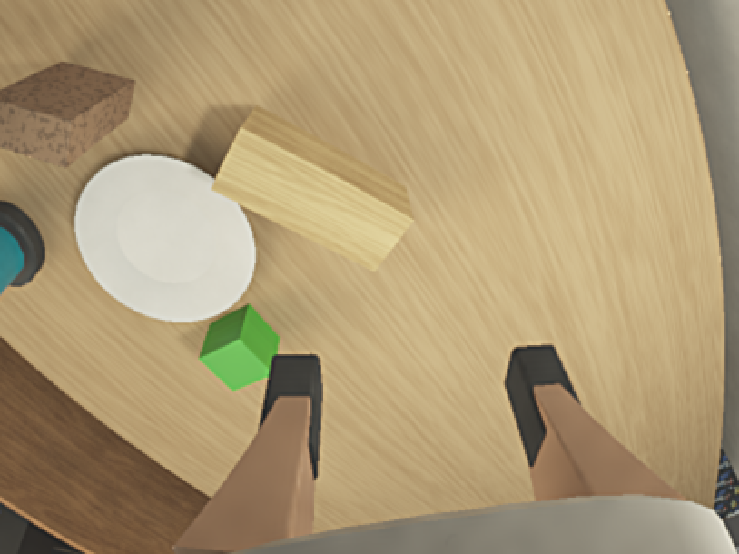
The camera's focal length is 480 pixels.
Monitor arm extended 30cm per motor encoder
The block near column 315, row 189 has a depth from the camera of 31.1cm.
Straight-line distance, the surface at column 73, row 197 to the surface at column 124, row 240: 6.1cm.
